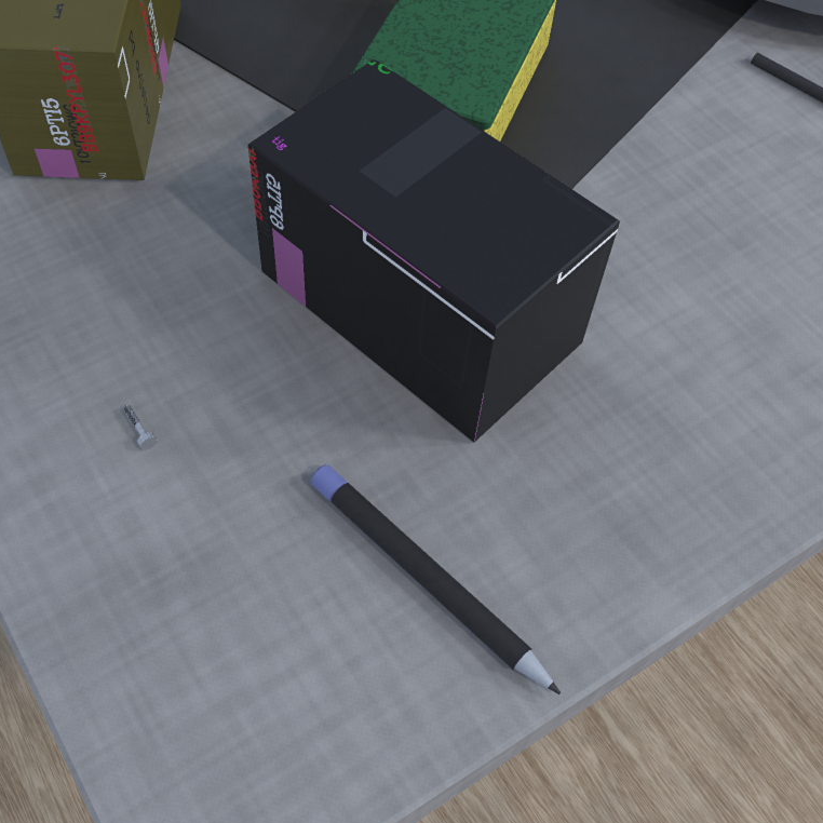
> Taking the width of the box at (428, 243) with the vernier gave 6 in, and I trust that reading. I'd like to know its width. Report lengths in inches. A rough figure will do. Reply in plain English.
The answer is 6 in.
